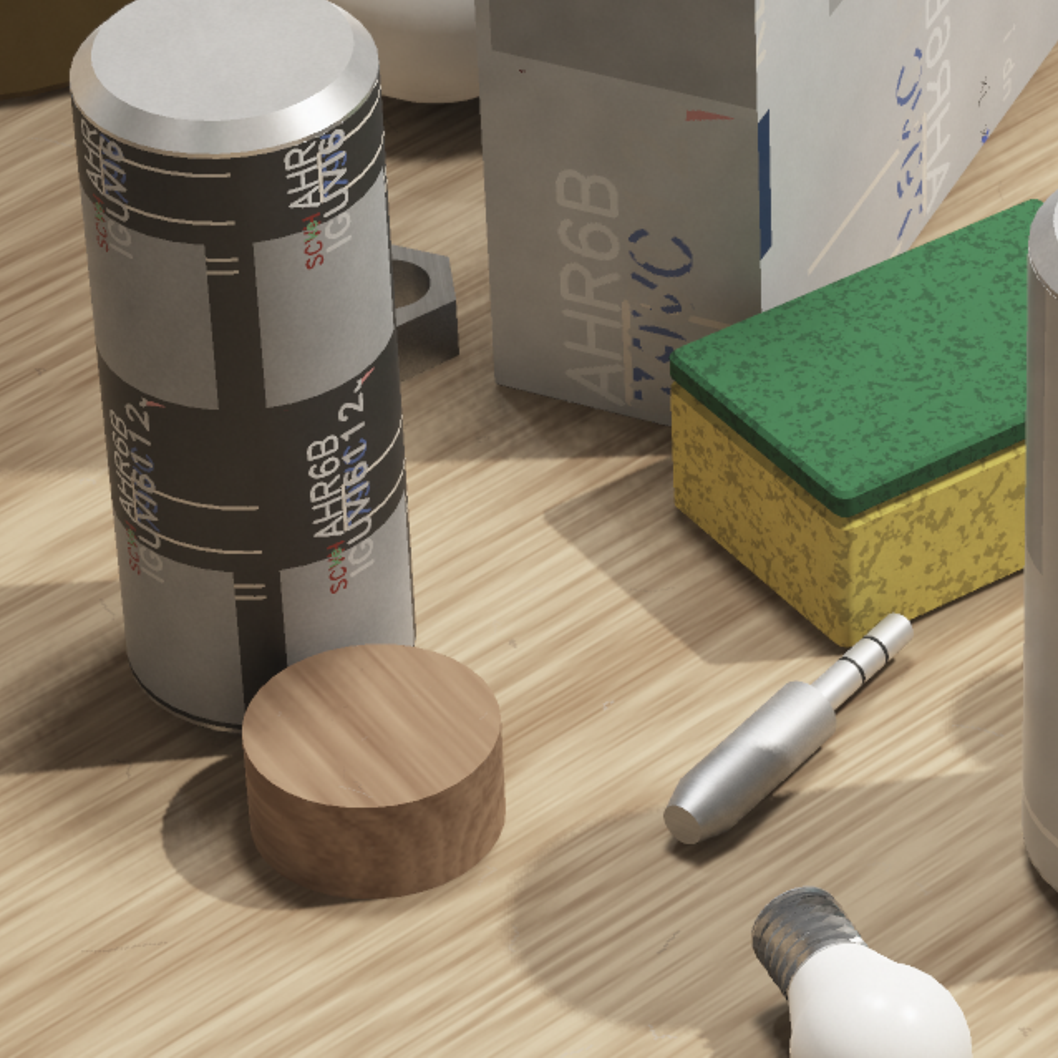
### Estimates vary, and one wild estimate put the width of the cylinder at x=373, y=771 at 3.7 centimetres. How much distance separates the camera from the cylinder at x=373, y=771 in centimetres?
It's roughly 107.2 centimetres from the lens.

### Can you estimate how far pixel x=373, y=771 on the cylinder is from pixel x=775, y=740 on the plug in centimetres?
About 7.3 centimetres apart.

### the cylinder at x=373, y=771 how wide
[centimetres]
Around 4.5 centimetres, I'd say.

